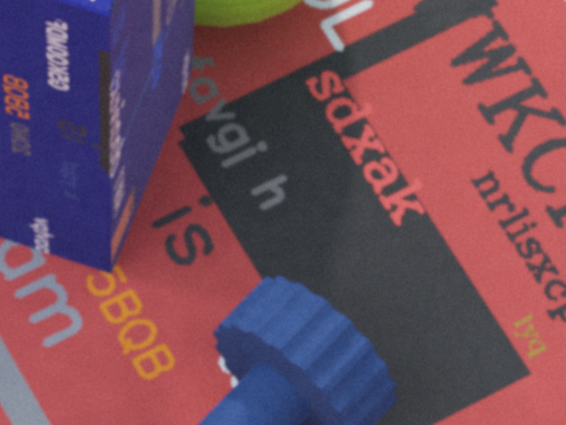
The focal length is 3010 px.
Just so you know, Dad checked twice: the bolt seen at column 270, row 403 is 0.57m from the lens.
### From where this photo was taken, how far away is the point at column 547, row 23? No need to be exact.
roughly 0.64m

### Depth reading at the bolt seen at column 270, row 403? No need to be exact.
0.57m

